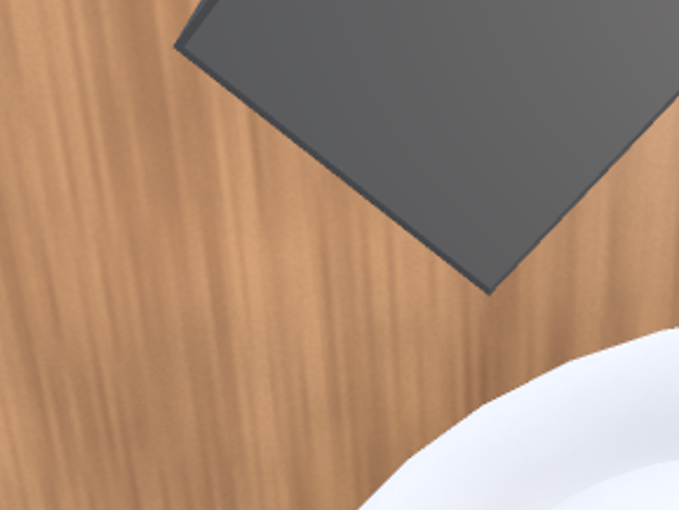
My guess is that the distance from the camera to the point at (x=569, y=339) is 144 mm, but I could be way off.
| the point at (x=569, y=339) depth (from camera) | 186 mm |
